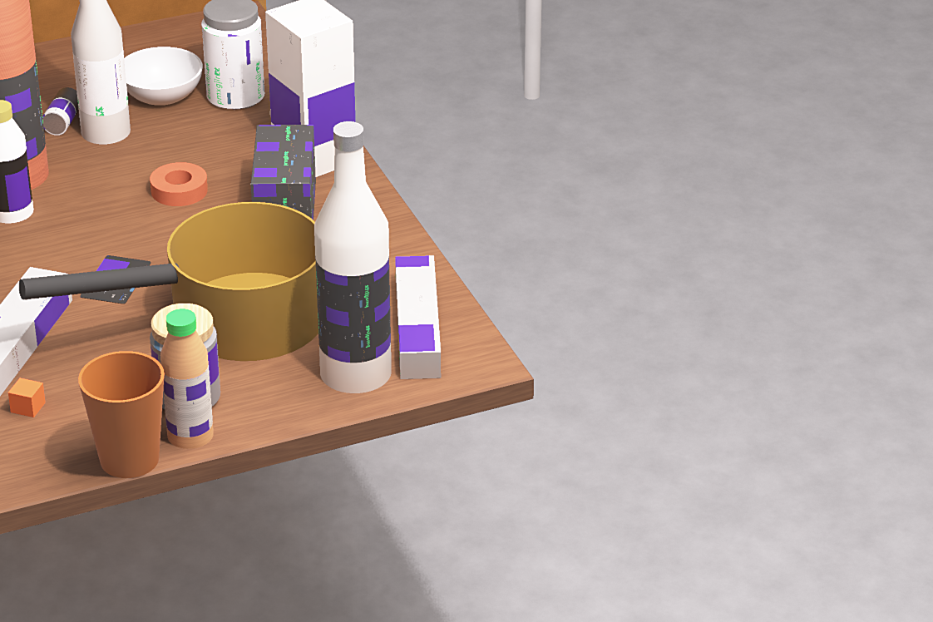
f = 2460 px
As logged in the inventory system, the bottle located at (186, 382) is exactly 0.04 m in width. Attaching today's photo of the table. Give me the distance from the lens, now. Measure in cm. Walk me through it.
True size ~ 4.0 cm (your figure)
Endpoints: (163, 380), (208, 376)
Size in pixels = sqrt((208 - 163)**2 + (380 - 376)**2) = 45 px
Distance from the camera = focal length * true size / size in pixels = 2460 * 4.0 / 45 = 218.7 cm
